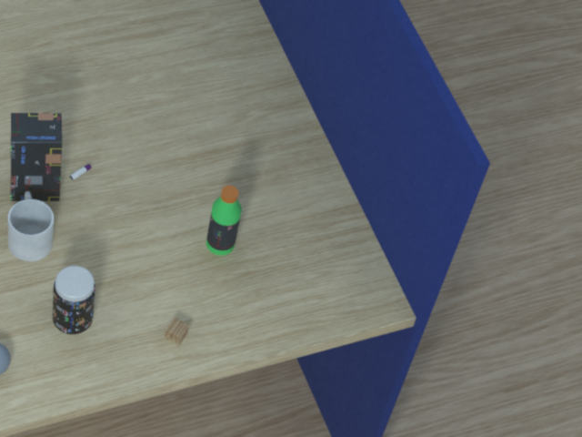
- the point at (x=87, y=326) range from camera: 2.79 metres.
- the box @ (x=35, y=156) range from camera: 2.84 metres.
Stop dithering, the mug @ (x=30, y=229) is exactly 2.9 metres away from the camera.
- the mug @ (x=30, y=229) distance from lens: 2.9 metres.
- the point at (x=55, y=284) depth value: 2.71 metres.
